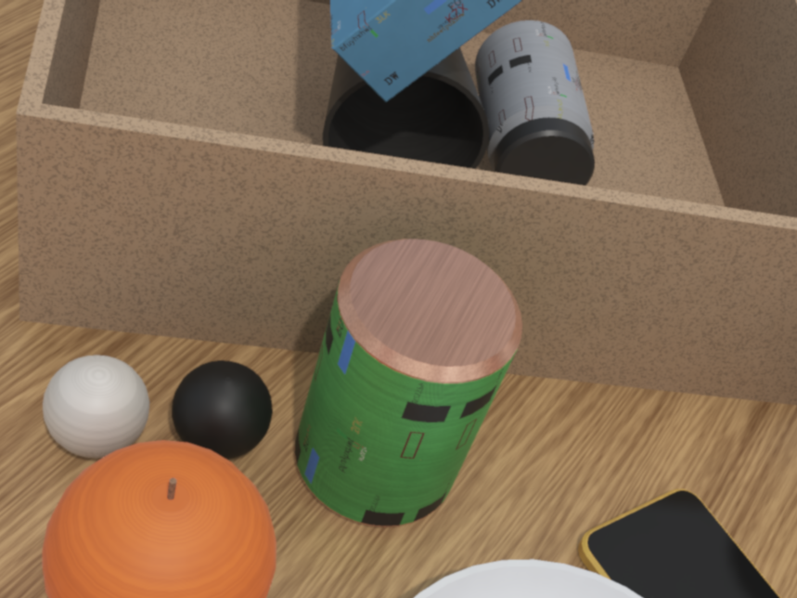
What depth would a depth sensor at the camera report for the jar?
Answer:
Looks like 63.5 centimetres.
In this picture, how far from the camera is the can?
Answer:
The depth is 43 centimetres.
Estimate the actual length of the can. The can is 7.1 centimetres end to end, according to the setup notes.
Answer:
7.1 centimetres end to end.
